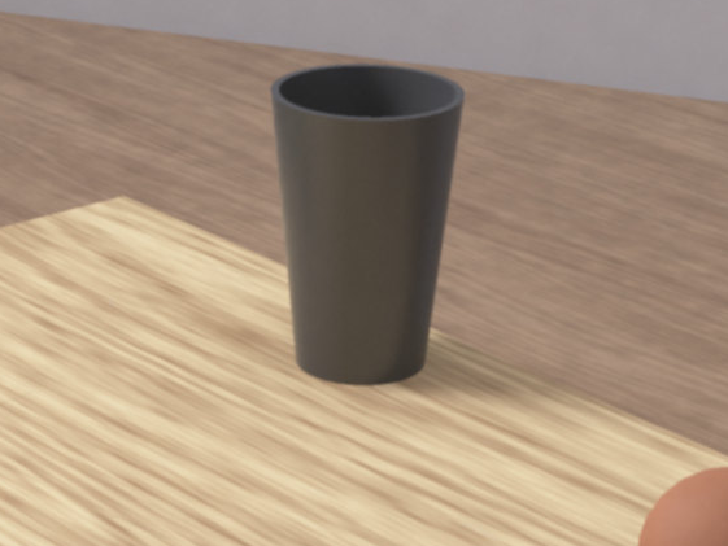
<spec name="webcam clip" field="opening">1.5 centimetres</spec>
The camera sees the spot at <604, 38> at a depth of 441 centimetres.
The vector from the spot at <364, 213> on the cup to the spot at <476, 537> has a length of 14.3 centimetres.
